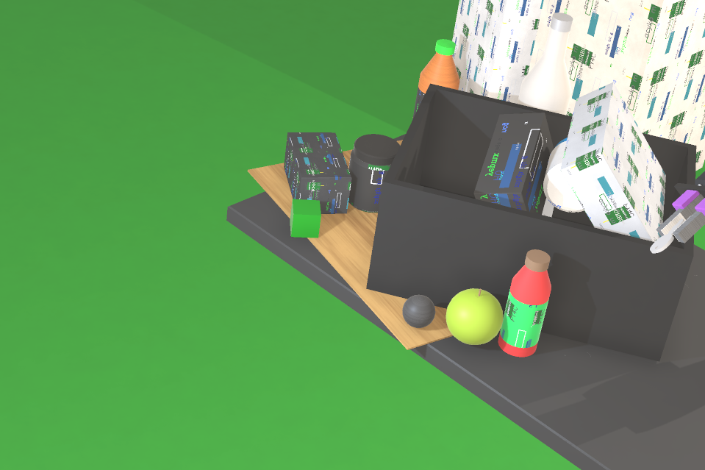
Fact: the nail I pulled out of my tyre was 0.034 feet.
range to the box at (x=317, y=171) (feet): 5.7
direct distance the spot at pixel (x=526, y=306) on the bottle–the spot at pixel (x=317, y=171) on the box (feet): 1.3
